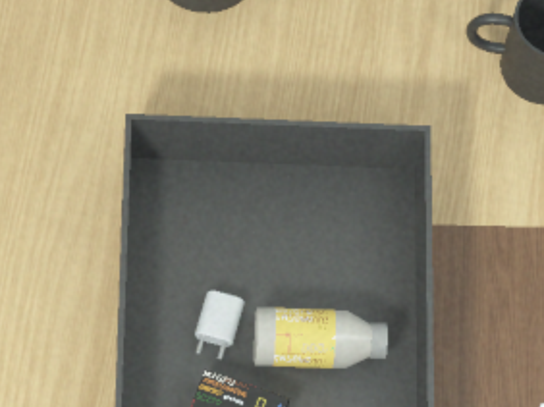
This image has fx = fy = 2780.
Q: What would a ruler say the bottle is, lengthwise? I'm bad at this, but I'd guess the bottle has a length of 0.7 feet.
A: 0.4 feet
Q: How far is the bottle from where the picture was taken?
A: 7.6 feet
